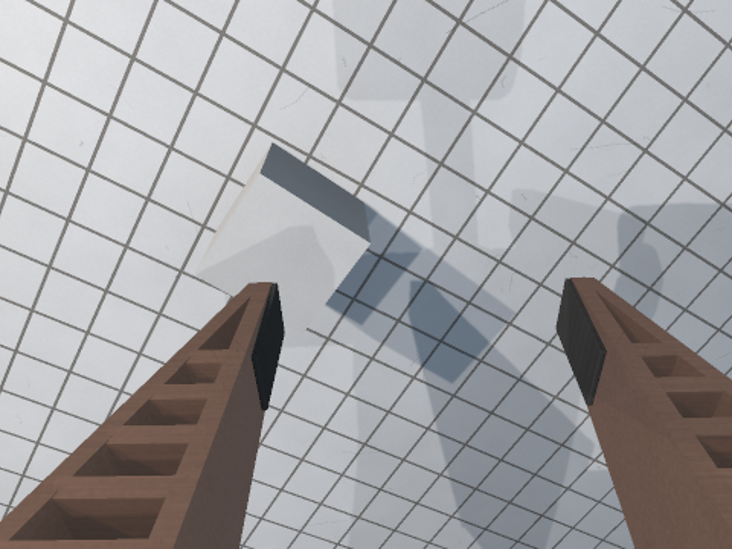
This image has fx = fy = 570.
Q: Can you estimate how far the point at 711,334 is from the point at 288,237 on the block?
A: 17.7 cm
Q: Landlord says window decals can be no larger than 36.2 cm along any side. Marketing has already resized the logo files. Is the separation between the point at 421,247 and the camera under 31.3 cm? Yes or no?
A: yes
